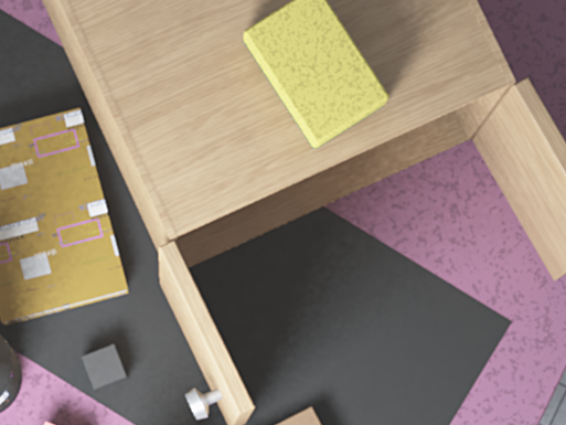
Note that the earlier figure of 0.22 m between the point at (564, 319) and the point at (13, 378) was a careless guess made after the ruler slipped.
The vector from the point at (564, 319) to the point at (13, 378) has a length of 0.52 m.
